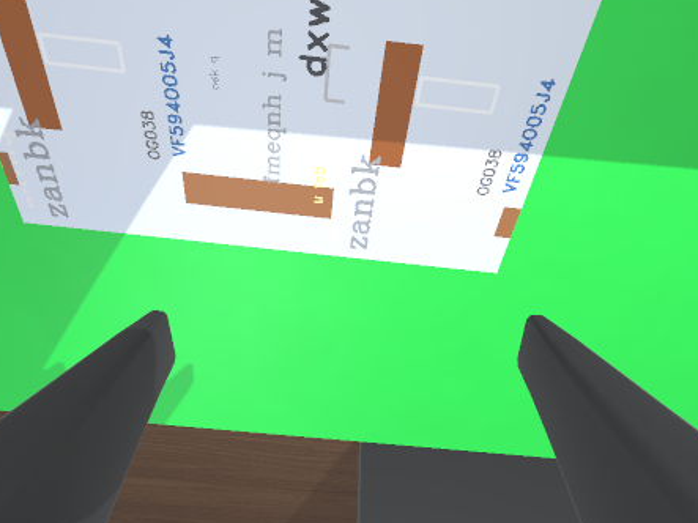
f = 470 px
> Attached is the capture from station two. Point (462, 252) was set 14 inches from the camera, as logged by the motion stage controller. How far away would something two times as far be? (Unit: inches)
28 inches.
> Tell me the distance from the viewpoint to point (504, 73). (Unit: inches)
About 10.9 inches.
